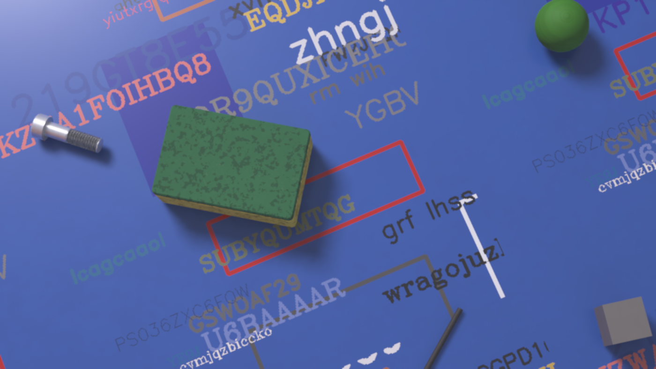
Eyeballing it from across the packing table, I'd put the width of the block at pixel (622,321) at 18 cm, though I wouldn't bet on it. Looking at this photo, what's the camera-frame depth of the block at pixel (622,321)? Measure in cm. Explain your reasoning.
Real span ≈ 3.4 cm
Edge pixels: (598, 326), (646, 316)
Apparent span = √((646 − 598)² + (326 − 316)²) = 49 px
Focal length ≈ 1050 px
Distance = focal length × real span ÷ apparent span = 1050 × 3.4 ÷ 49 = 72.9 cm
